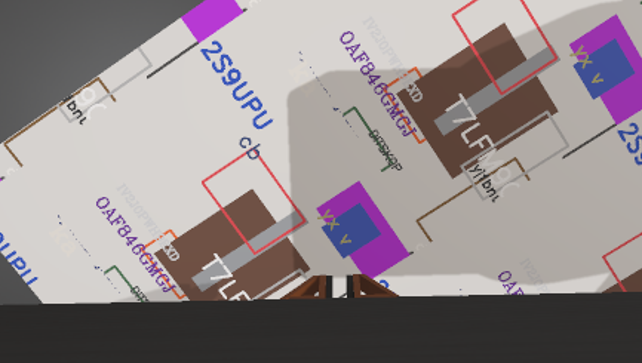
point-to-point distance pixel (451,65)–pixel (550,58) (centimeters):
3.3
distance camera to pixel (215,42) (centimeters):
18.3
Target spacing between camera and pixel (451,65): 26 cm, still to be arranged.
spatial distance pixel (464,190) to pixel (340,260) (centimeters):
5
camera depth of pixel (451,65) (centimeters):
18.4
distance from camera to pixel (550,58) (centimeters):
18.3
